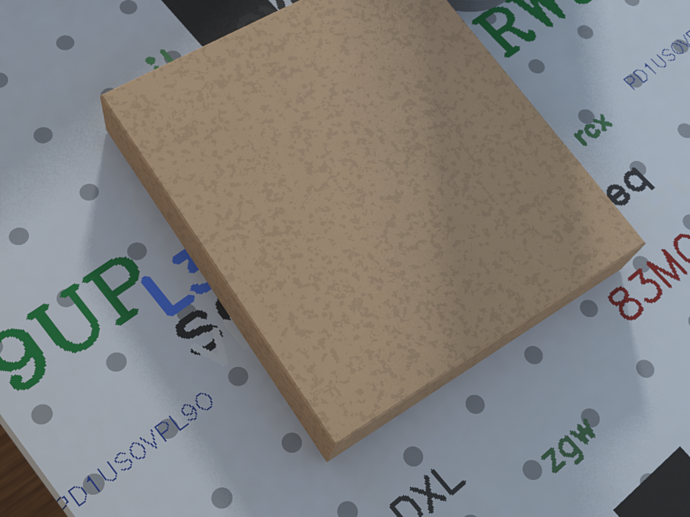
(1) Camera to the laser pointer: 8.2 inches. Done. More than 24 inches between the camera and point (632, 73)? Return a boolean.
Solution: False
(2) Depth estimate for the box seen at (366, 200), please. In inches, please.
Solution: About 15.8 inches
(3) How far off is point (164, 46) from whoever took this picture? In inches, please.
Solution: About 17.8 inches
